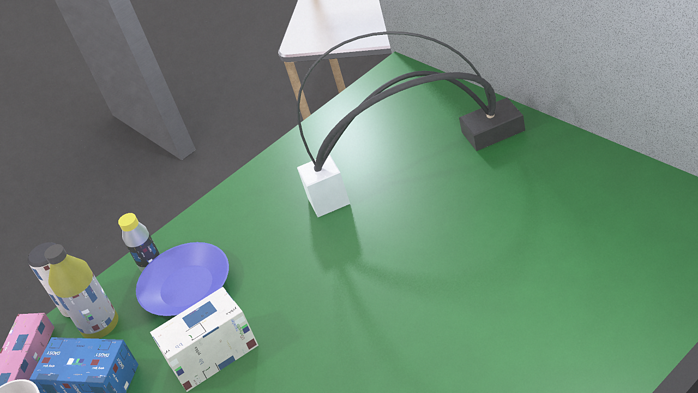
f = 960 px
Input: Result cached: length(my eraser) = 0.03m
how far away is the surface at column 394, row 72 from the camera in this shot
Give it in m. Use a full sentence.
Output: Measured from the camera, the surface at column 394, row 72 is 1.9m away.
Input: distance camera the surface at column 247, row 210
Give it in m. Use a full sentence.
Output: Relative to the camera, the surface at column 247, row 210 sits at a depth of 1.7m.
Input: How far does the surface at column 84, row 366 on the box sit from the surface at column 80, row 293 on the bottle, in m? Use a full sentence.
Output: Going straight from the surface at column 80, row 293 on the bottle to the surface at column 84, row 366 on the box covers 0.12m.
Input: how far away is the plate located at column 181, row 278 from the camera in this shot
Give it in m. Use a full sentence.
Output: The camera is separated from the plate located at column 181, row 278 by 1.6m.
